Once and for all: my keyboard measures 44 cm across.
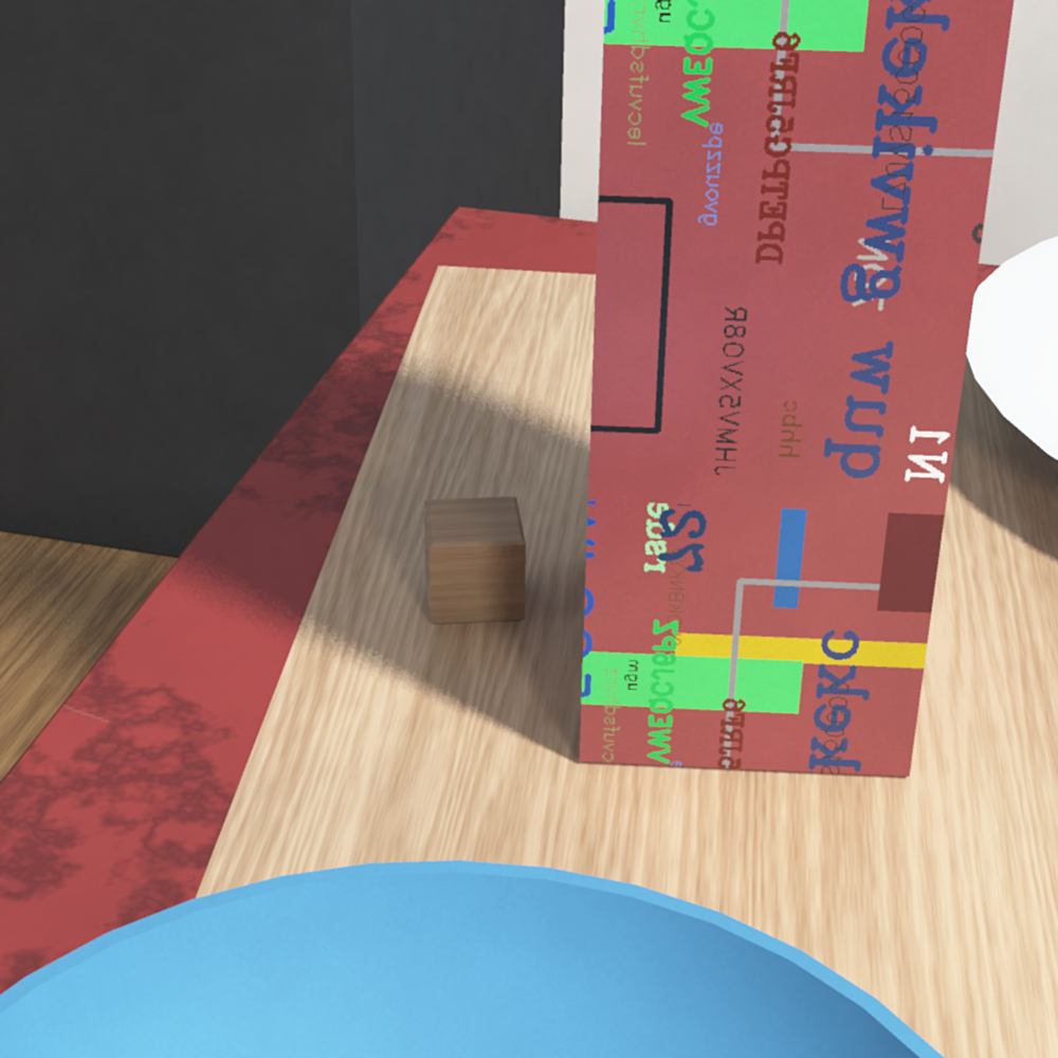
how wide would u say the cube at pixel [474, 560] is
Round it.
2 cm, roughly.

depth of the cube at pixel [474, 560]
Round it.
It's 45 cm away.

